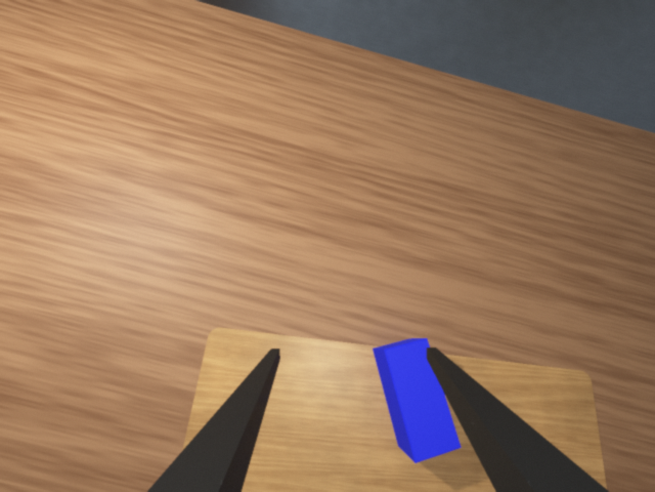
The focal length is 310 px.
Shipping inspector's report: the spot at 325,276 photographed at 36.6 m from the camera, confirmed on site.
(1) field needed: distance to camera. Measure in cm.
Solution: It looks closer to 36.6 cm, so I'd double-check that 36.6 m.
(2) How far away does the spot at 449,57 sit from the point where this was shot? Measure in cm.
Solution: Its depth is about 140.4 cm.
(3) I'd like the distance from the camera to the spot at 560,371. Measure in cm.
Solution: 36.1 cm, roughly.
